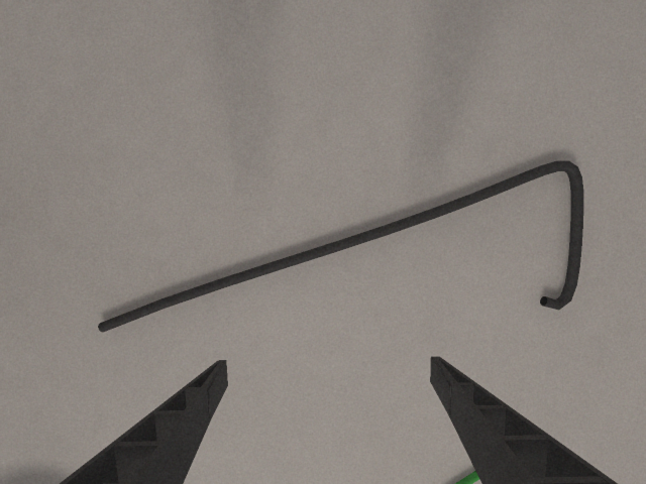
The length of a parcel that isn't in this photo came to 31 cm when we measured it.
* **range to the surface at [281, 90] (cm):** 20.6
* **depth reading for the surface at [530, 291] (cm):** 22.6
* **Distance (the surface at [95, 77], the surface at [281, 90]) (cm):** 11
